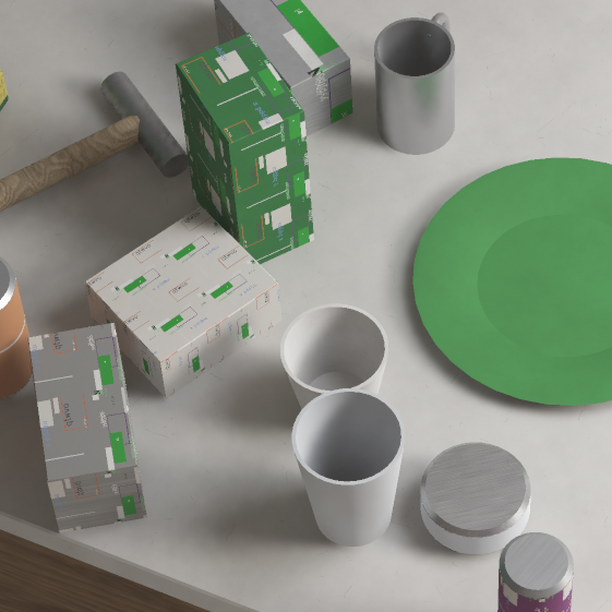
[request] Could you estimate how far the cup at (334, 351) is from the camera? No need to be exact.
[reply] 2.1 meters
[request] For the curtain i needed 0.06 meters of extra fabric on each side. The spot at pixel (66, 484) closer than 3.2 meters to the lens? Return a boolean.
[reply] True
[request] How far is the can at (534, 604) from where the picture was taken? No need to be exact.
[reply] 1.8 meters
